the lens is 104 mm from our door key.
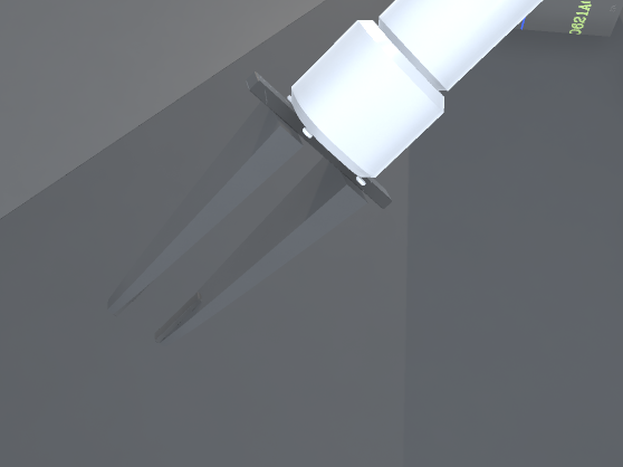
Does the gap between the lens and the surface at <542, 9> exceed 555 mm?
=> Yes
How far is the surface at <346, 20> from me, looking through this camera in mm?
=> 865 mm
